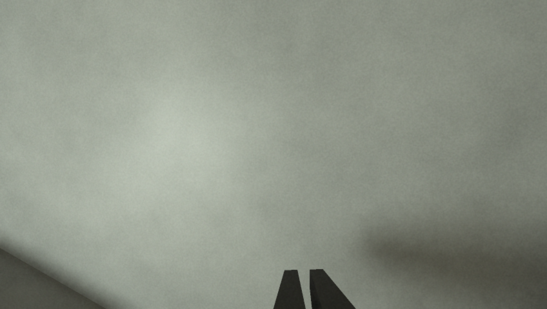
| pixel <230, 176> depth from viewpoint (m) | 0.163 |
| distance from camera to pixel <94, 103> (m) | 0.174 |
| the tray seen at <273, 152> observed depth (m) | 0.156 |
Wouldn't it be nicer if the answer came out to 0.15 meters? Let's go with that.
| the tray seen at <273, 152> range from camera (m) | 0.156 |
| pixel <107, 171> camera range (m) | 0.177 |
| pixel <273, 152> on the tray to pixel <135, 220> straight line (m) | 0.078 |
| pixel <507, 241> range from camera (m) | 0.14 |
